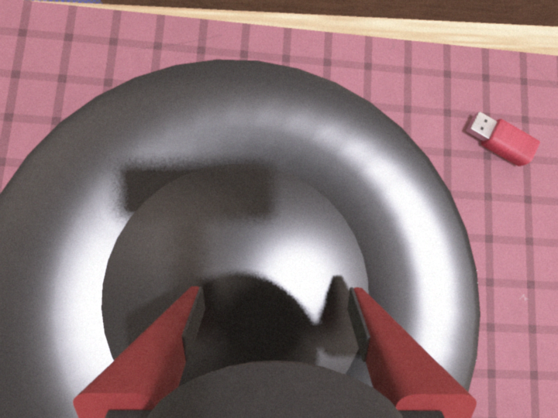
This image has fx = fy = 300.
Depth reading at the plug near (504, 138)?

roughly 17.1 cm

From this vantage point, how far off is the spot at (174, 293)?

roughly 15.5 cm

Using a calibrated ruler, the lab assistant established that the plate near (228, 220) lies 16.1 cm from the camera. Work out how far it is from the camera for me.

16.1 cm

